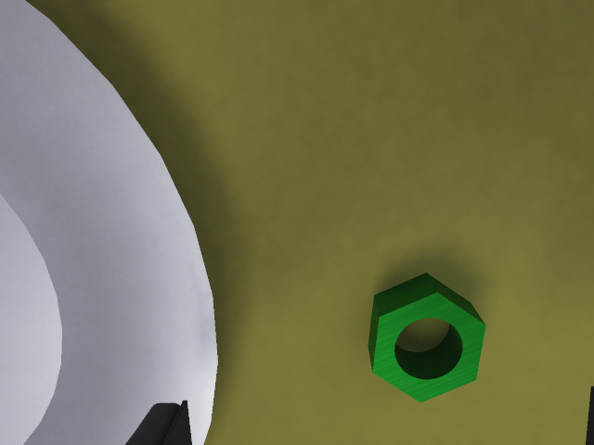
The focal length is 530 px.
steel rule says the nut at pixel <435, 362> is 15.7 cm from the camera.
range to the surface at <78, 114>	13.4 cm.
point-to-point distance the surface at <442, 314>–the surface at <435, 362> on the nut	2.1 cm.
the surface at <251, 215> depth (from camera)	15.6 cm.
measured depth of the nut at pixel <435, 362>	15.7 cm.
